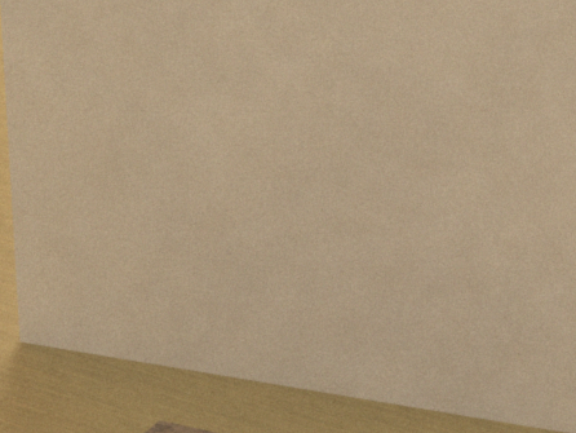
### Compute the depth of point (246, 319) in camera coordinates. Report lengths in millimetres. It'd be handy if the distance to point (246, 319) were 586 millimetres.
782 millimetres

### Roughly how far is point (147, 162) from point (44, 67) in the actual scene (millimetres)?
56 millimetres

